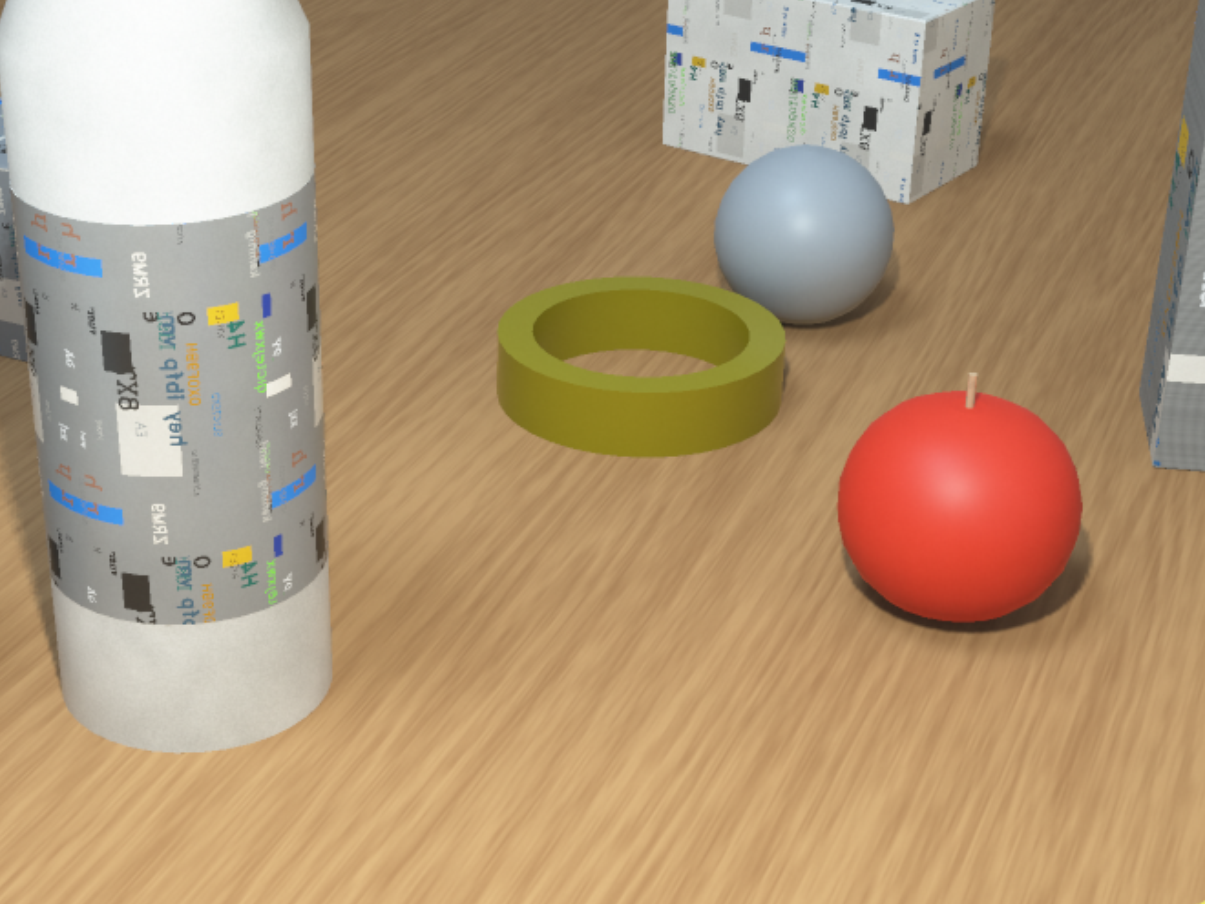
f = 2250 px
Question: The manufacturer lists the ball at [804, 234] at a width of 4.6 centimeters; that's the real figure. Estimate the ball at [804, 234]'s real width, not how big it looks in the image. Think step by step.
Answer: True size ≈ 4.6 cm (as stated)
So the width is 4.6 cm.
